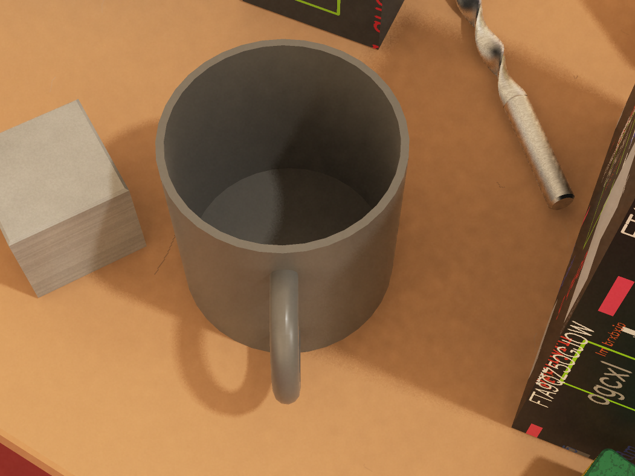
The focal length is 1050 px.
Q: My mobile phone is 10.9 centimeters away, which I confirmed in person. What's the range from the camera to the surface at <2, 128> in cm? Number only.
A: 48.6
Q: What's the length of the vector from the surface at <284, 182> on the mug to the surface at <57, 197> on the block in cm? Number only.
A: 10.4
